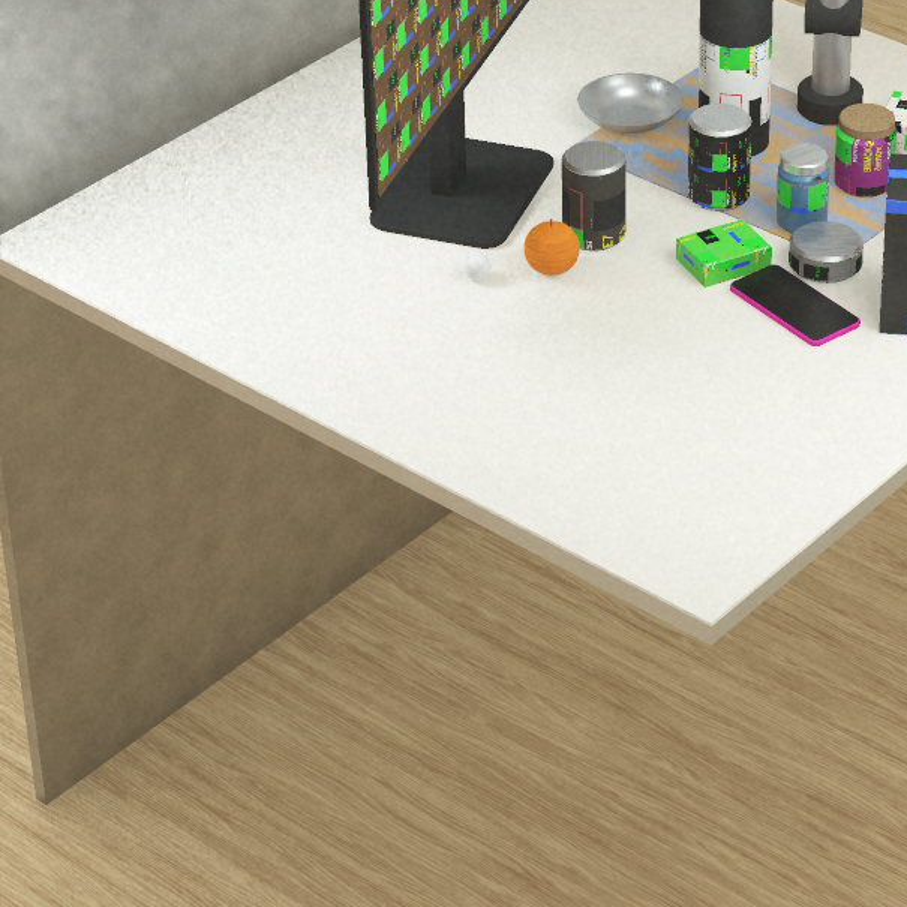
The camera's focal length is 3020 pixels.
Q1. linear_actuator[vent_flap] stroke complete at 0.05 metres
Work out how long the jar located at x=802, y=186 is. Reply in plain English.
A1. 0.1 metres or so.

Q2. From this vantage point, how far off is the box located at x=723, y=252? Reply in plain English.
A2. It's 3.47 metres away.

